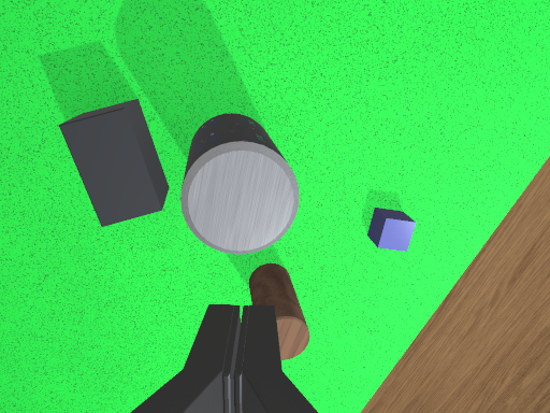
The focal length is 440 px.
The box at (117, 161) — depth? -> around 29 centimetres
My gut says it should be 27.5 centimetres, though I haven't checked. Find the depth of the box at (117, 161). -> around 29 centimetres
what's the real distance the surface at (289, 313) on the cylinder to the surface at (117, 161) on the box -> around 15.8 centimetres
